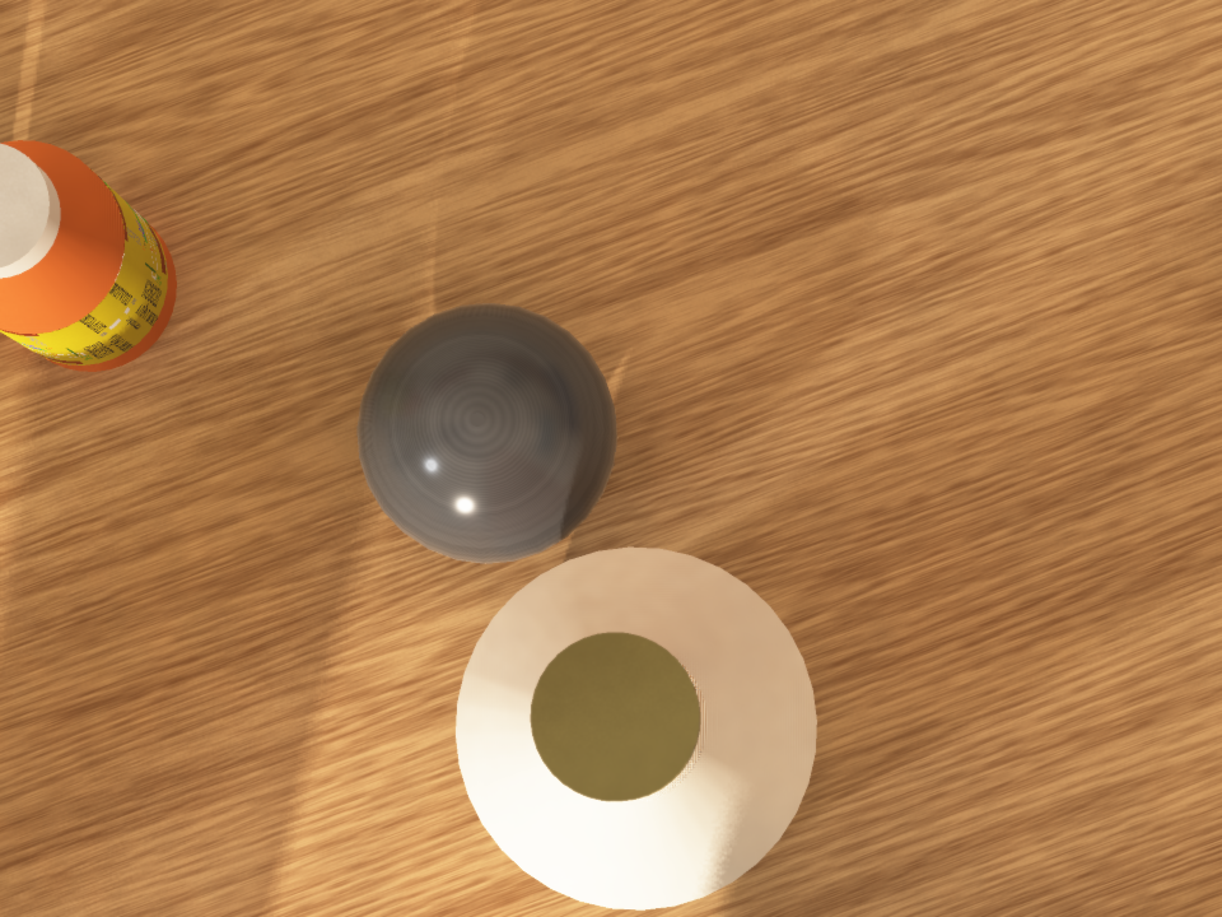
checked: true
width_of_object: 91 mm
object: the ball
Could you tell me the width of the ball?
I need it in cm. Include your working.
Real span ≈ 9.1 cm, as given
There's nothing to calculate: the width is 9.1 cm.
